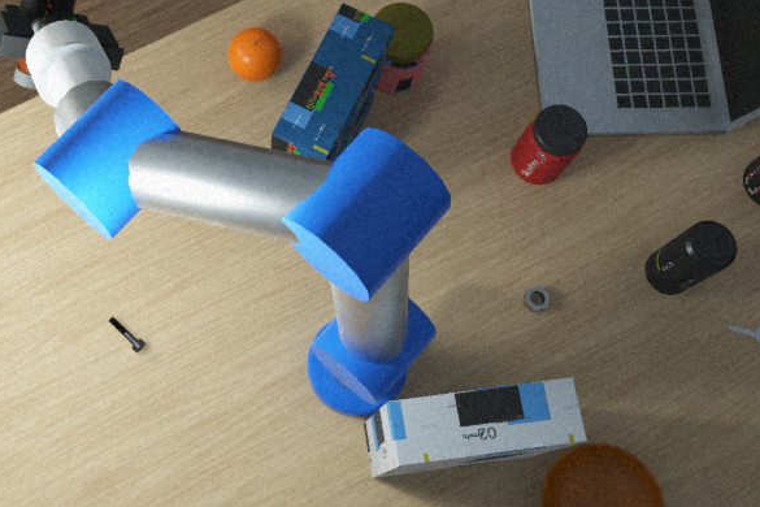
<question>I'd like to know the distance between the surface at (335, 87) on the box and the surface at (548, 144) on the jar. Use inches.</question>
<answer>10.4 inches</answer>
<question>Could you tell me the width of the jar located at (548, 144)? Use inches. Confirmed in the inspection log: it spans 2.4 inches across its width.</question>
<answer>2.4 inches</answer>
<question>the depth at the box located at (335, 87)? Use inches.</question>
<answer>45.4 inches</answer>
